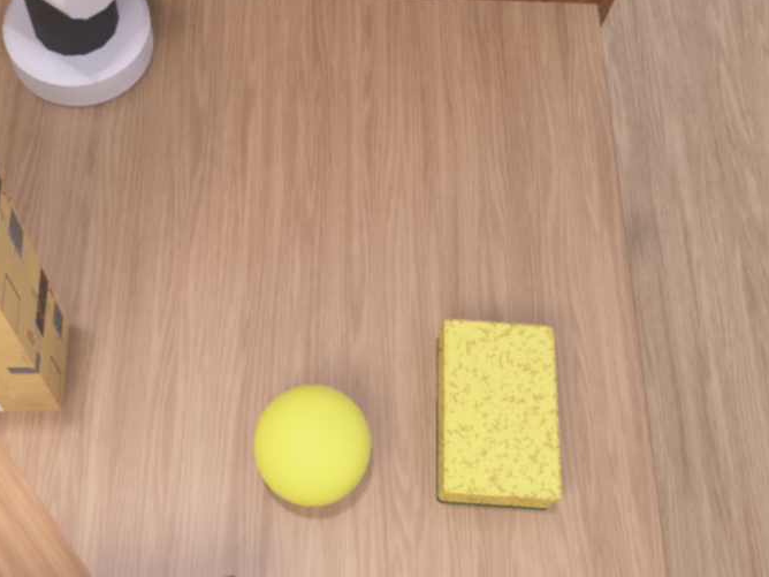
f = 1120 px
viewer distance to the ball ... 604mm
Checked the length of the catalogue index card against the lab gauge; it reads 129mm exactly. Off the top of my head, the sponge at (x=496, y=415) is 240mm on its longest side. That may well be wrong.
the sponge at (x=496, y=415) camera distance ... 646mm
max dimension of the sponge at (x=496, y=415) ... 104mm
